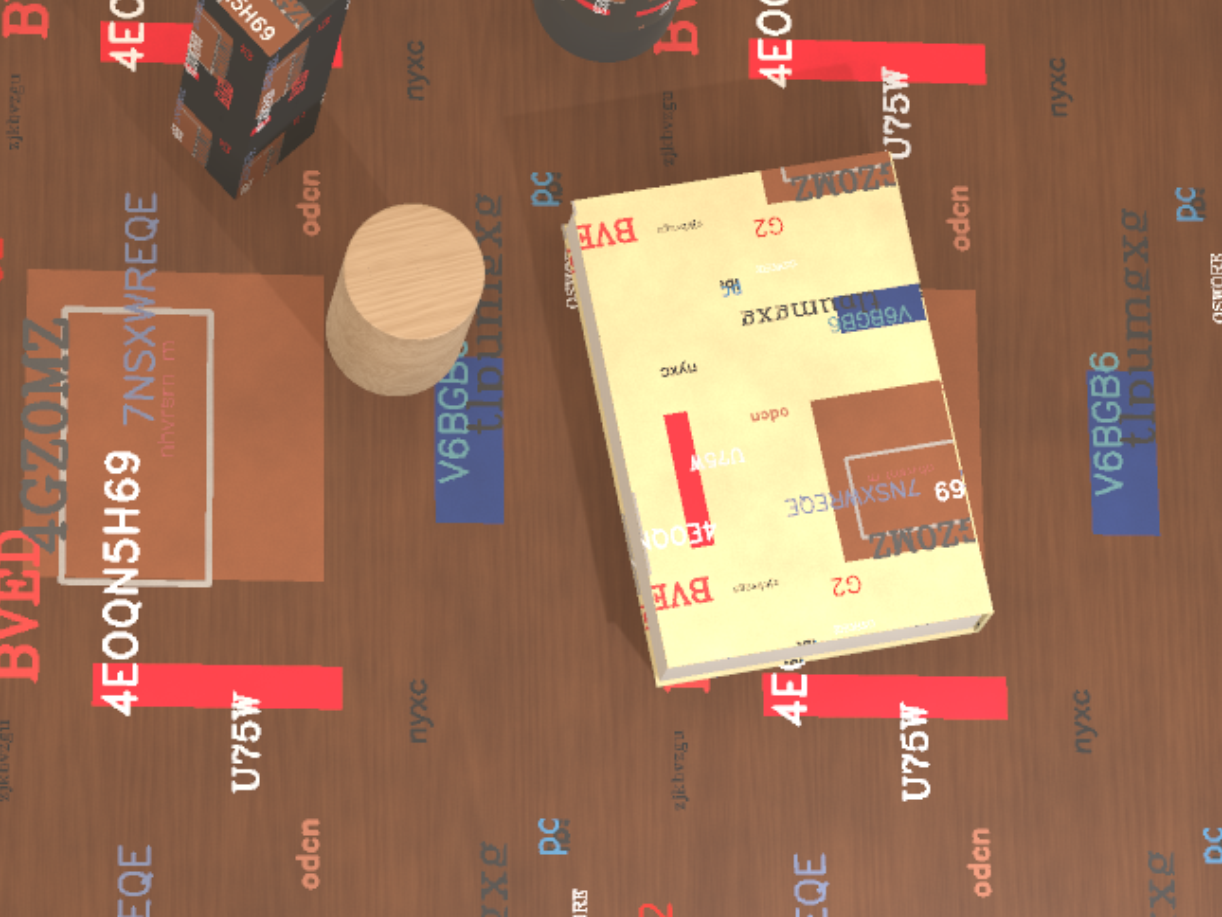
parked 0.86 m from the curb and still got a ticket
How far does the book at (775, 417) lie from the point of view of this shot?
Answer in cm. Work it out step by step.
Physical span ≈ 13.6 cm
Edges: (609, 450), (940, 382)
Apparent span = √((940 - 609)² + (450 - 382)²) = 338 px
Focal length ≈ 6610 px
Depth = focal length × physical span / apparent span = 6610 × 13.6 / 338 = 266.0 cm
